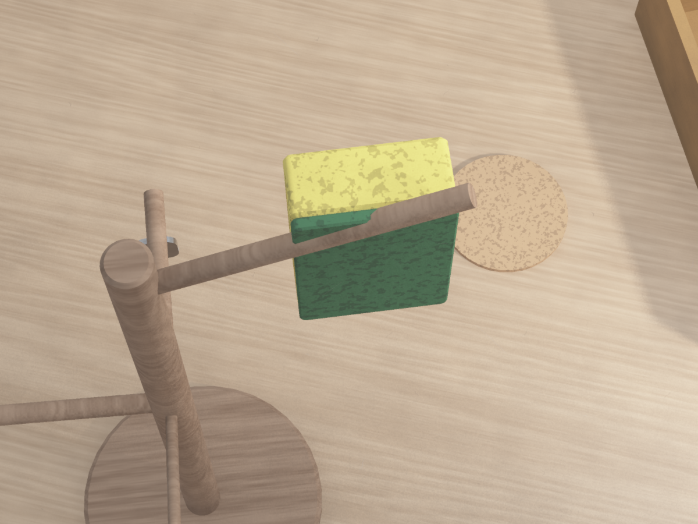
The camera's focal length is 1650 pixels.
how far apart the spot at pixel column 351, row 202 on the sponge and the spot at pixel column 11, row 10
62.3 centimeters.

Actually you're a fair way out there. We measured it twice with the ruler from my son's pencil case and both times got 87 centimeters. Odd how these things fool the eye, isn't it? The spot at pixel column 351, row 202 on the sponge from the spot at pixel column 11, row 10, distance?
87 centimeters.

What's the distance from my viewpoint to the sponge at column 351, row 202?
96.5 centimeters.

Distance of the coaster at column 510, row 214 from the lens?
163.1 centimeters.

